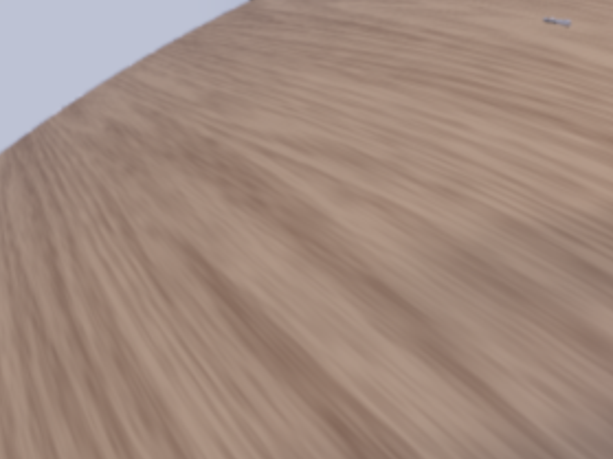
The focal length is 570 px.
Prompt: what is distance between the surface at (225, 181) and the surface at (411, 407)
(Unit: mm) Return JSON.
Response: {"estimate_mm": 220}

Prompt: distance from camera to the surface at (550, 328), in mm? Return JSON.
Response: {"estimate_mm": 197}

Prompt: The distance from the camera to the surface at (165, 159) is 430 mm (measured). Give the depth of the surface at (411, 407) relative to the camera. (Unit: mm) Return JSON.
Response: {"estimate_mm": 190}

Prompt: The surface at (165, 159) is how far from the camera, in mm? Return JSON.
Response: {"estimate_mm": 430}

